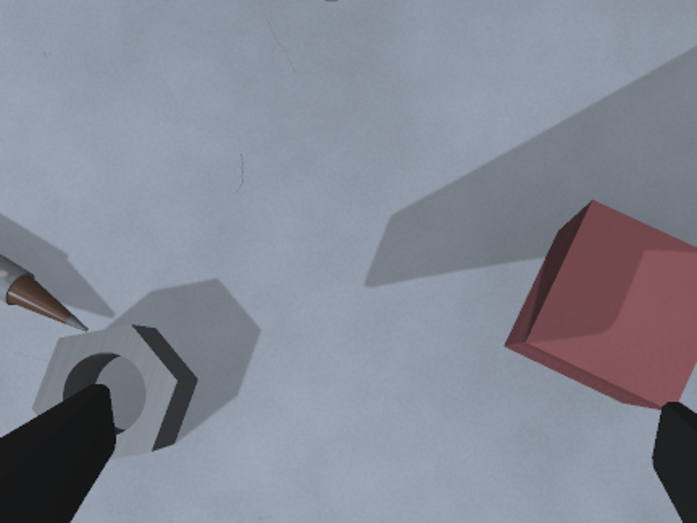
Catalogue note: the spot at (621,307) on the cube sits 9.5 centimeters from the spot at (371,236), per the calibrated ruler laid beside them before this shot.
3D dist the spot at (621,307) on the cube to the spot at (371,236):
9.5 centimeters
